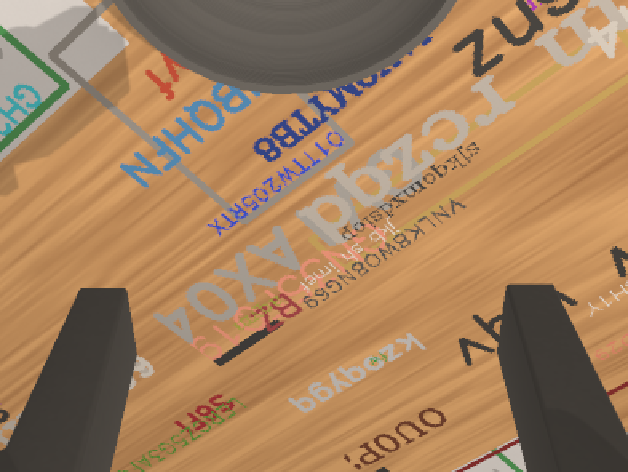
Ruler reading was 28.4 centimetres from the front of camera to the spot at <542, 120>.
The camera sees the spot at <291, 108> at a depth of 28.1 centimetres.
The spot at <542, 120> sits 28.4 centimetres from the camera.
